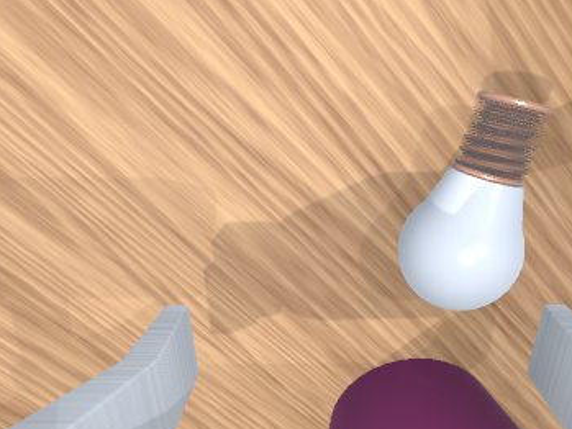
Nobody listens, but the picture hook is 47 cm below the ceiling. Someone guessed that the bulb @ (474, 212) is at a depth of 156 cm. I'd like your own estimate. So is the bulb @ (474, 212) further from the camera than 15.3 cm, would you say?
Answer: No.
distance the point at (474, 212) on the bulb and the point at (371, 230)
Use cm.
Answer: About 3.4 cm.
